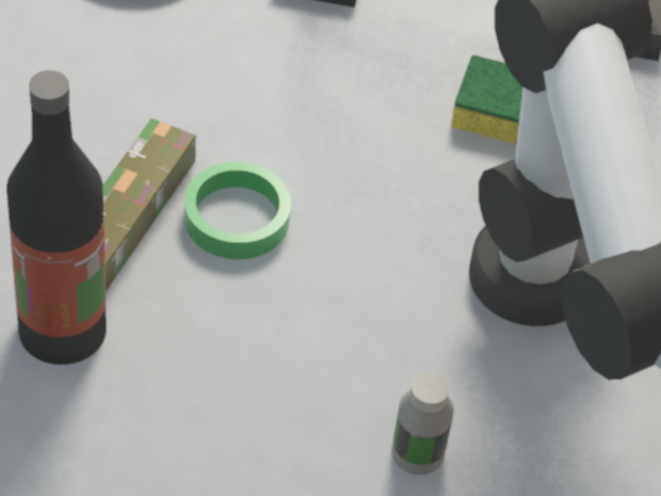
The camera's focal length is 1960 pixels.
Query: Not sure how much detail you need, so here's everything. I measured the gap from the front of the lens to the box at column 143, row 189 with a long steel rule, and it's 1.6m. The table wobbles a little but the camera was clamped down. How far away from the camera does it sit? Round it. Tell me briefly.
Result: Relative to the camera, the box at column 143, row 189 sits at a depth of 1.6m.
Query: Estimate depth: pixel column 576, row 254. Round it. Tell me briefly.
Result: The distance between the lens and pixel column 576, row 254 is 1.6m.
